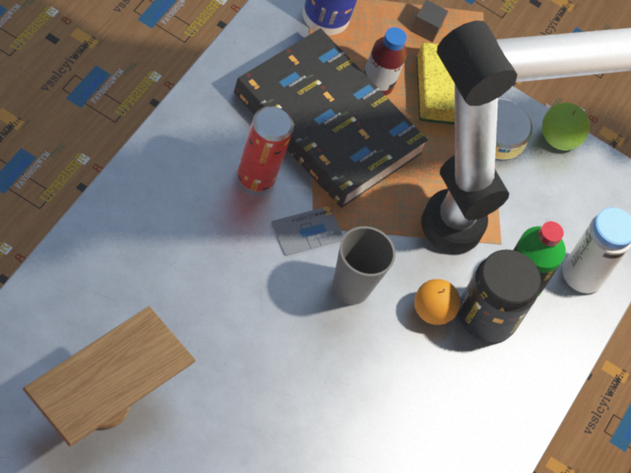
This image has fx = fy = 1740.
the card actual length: 0.08 m
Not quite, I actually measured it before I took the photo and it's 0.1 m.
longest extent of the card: 0.1 m
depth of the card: 2.76 m
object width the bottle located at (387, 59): 0.06 m
